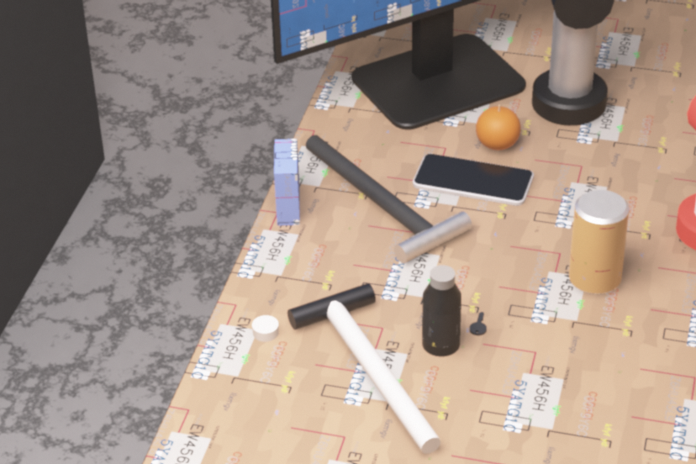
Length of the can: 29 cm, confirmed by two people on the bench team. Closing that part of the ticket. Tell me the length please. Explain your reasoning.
Physical size ≈ 29.0 cm (as stated)
No estimate is needed, so the answer is 29.0 cm.
